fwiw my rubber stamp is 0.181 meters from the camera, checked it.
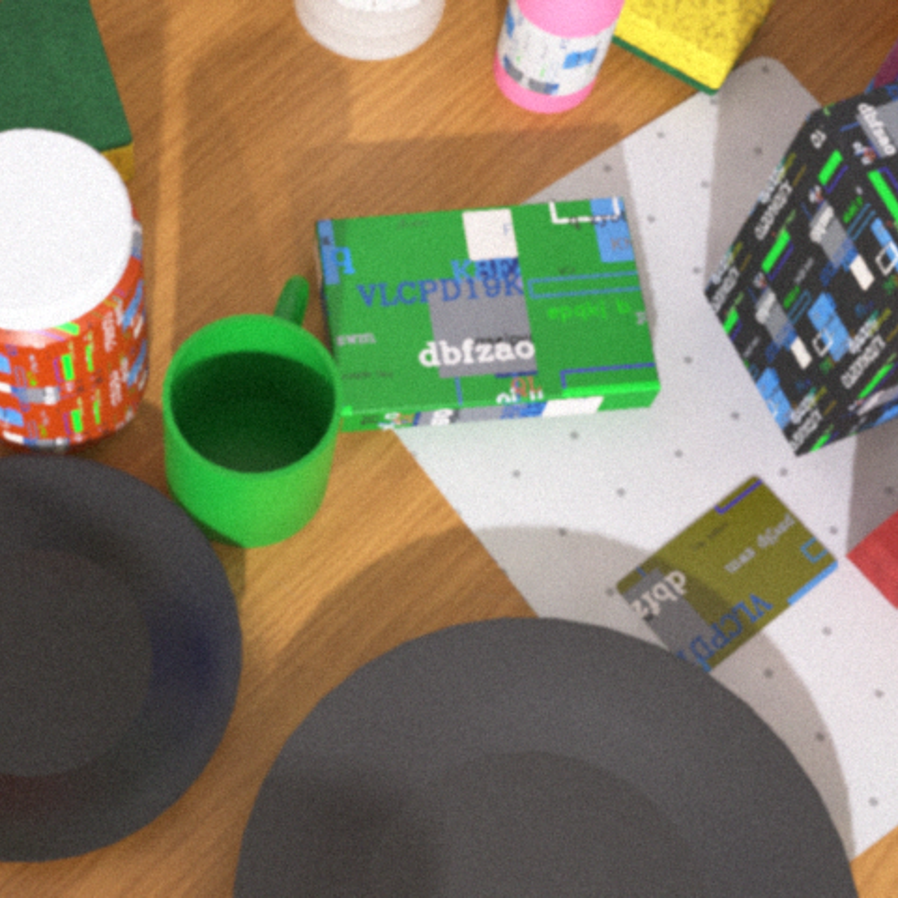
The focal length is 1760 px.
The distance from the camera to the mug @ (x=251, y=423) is 0.796 meters.
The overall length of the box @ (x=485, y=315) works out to 0.145 meters.
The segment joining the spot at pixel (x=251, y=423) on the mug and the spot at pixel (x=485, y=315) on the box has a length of 0.116 meters.
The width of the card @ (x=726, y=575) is 0.053 meters.
